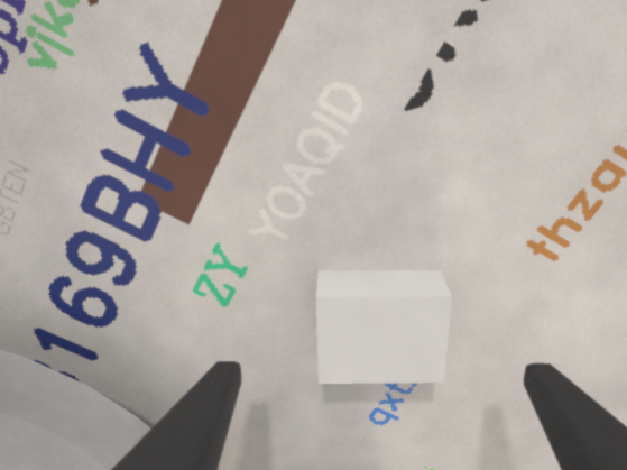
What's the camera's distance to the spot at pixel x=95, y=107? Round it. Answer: About 16 centimeters from the camera.
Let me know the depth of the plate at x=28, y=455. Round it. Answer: About 20 centimeters from the camera.
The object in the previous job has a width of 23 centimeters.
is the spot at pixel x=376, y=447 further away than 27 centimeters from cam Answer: No
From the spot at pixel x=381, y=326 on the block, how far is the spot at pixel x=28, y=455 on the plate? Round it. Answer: Around 15 centimeters, point to point.
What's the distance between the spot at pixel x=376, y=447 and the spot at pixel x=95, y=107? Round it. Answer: Close to 16 centimeters.
